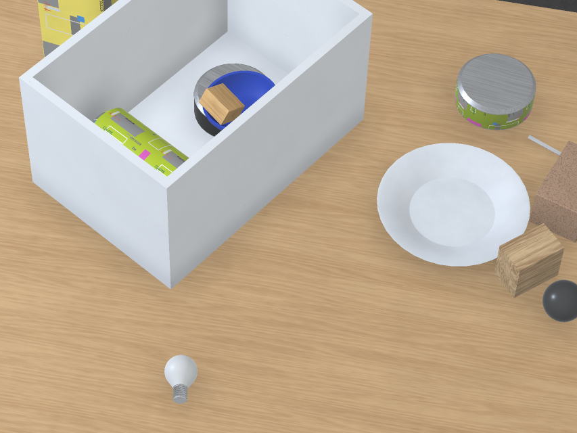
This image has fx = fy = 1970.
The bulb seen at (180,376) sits 1.9 meters from the camera.
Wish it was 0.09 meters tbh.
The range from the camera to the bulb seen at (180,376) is 1.9 meters.
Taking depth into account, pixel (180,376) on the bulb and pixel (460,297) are 0.3 meters apart.
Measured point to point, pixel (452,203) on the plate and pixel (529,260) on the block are 0.13 meters apart.
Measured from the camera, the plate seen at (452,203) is 2.05 meters away.
